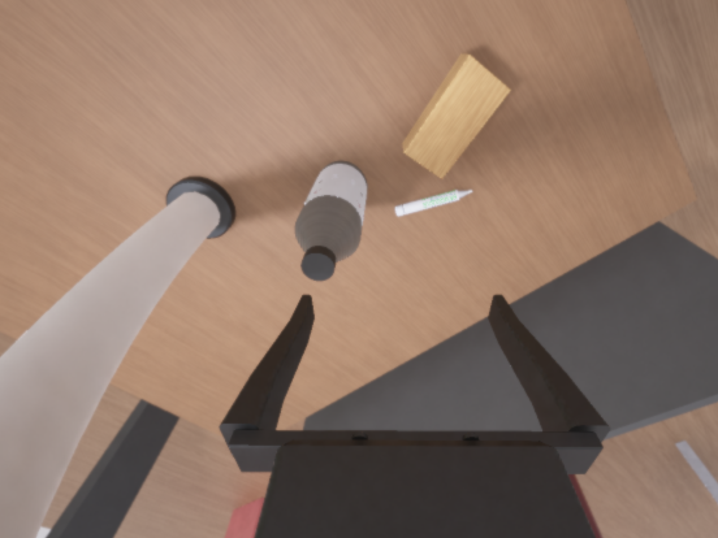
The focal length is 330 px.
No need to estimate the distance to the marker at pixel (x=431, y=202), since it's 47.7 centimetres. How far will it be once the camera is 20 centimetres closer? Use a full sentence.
That would be 27.7 centimetres.
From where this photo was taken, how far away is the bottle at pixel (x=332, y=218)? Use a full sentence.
The distance between the lens and the bottle at pixel (x=332, y=218) is 33.4 centimetres.
